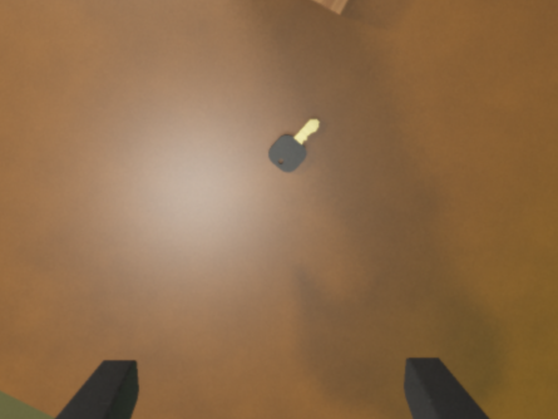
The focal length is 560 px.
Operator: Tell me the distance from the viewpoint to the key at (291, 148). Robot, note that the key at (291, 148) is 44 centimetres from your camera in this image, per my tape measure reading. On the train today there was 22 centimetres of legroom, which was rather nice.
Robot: 44 centimetres.
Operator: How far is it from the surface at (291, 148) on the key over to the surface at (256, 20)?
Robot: About 10 centimetres.
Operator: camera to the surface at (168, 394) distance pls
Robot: About 52 centimetres.
